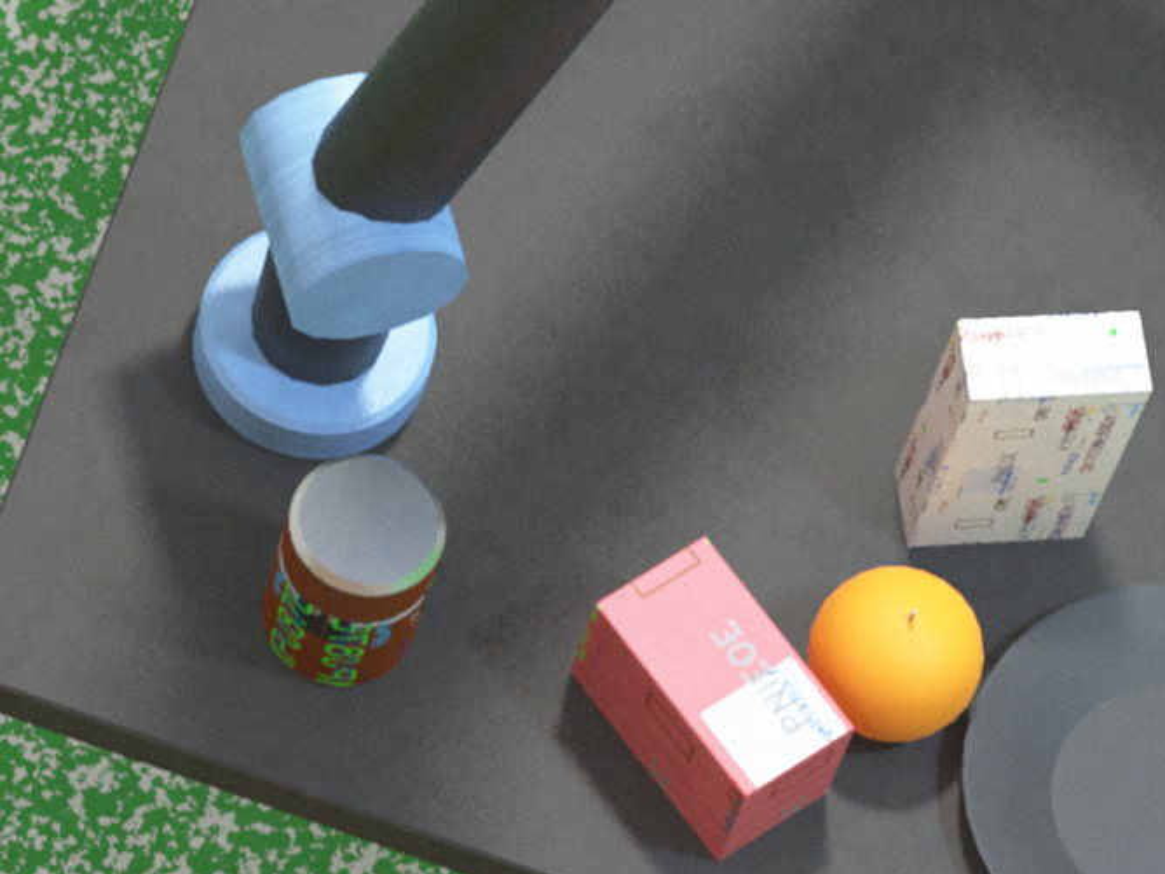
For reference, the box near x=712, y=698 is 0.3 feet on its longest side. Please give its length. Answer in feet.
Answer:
That's given as 0.3 feet.
